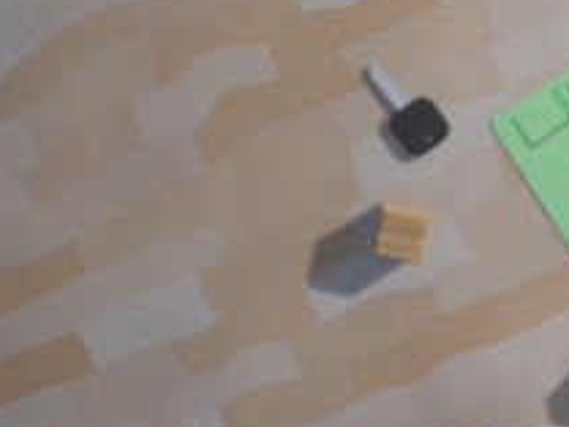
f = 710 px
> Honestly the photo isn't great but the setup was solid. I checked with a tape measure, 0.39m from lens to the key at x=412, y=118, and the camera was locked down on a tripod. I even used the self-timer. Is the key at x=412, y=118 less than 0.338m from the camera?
Nope.
